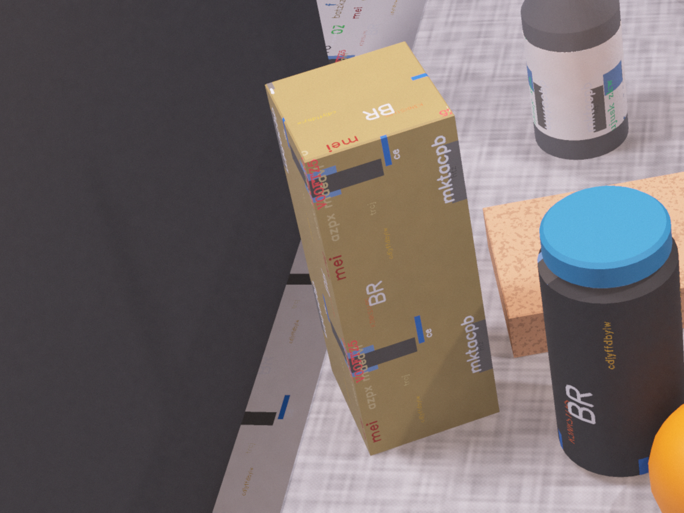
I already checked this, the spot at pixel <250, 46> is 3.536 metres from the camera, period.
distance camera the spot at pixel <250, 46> 3.536 metres
